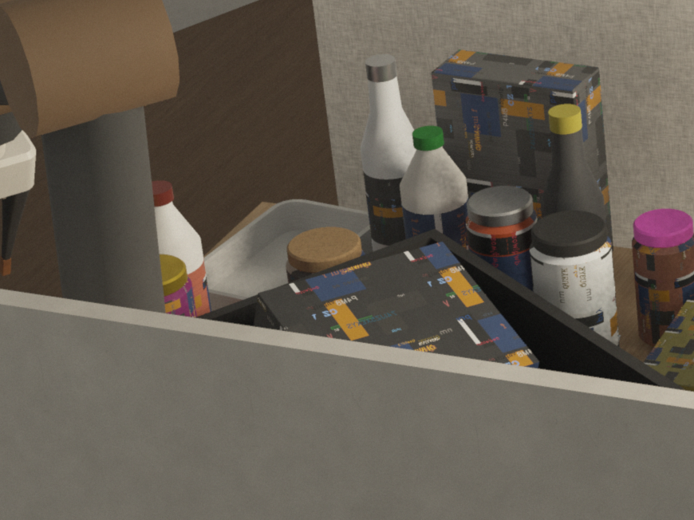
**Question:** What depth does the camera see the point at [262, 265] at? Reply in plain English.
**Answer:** Approximately 3 m.

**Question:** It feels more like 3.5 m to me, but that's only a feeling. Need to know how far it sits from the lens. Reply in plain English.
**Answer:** I'd estimate 3 m.

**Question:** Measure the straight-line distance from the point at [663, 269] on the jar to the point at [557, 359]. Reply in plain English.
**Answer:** Roughly 0.17 m.

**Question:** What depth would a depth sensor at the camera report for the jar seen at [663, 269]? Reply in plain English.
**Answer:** The camera is 2.72 m from the jar seen at [663, 269].

